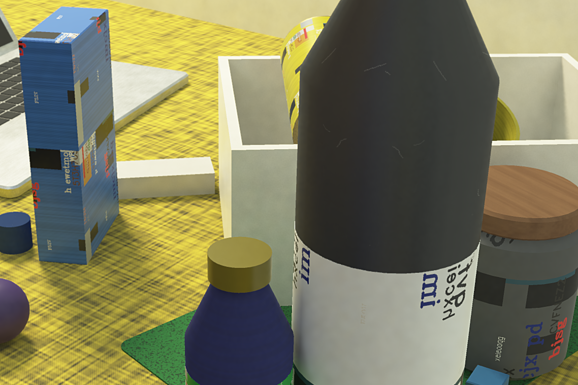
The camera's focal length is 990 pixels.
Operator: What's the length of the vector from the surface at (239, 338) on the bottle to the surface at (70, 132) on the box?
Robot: approx. 300 mm
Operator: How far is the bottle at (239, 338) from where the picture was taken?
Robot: approx. 455 mm
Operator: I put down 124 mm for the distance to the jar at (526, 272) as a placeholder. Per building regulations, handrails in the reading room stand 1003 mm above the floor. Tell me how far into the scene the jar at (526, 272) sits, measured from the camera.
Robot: approx. 586 mm
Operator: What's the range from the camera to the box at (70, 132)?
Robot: approx. 701 mm
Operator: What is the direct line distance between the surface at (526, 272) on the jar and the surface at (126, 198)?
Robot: approx. 388 mm
